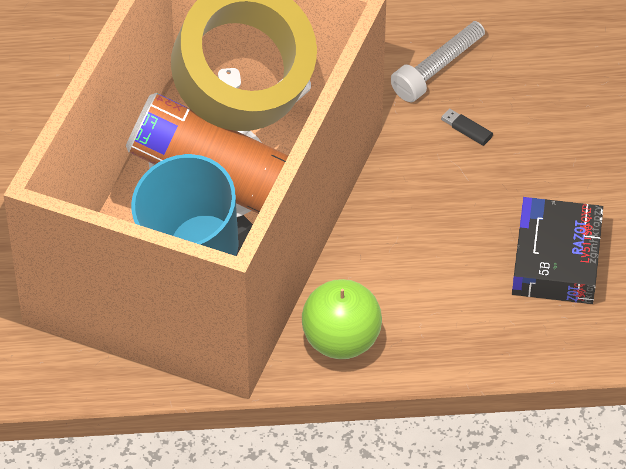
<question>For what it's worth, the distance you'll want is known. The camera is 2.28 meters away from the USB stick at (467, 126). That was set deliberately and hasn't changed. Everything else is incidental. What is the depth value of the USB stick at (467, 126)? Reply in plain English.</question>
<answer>Seen from the camera, the USB stick at (467, 126) lies at a depth of 2.28 meters.</answer>
